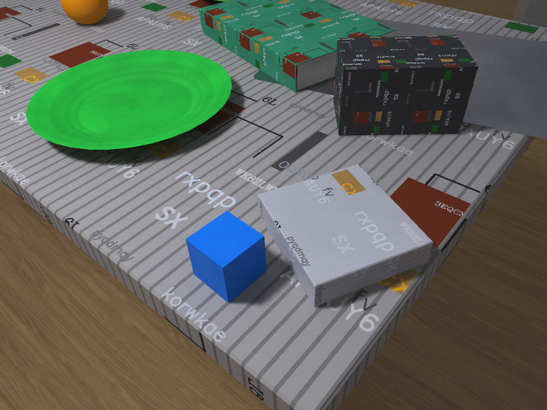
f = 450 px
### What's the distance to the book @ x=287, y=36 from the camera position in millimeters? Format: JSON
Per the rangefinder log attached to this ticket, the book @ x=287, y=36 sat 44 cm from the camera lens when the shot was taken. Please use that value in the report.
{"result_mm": 440}

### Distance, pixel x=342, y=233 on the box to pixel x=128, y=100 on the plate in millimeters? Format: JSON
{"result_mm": 253}

